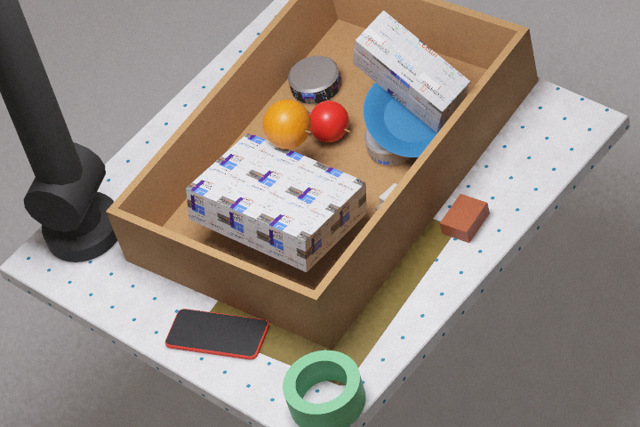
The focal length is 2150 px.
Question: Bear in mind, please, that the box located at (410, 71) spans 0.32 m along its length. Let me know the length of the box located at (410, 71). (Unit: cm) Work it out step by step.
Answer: Real size = 32.0 cm, as given
Answer: 32.0 cm
